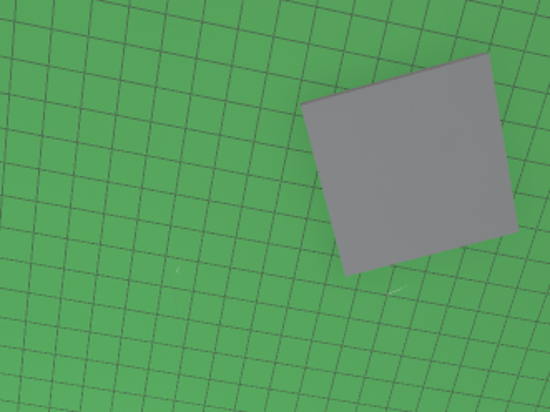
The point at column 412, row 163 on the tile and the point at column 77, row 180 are 10.1 cm apart.
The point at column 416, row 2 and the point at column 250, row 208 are 7.7 cm apart.
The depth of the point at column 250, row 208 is 23.4 cm.
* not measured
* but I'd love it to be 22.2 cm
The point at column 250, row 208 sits 23.4 cm from the camera.
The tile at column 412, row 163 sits 22.6 cm from the camera.
